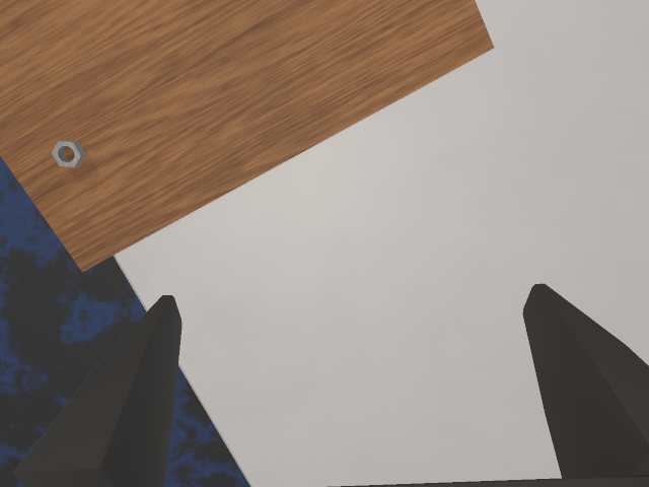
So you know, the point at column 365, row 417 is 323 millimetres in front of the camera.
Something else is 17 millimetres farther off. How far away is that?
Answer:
That would be 340 millimetres.
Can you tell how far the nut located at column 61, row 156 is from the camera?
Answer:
The depth is 269 millimetres.
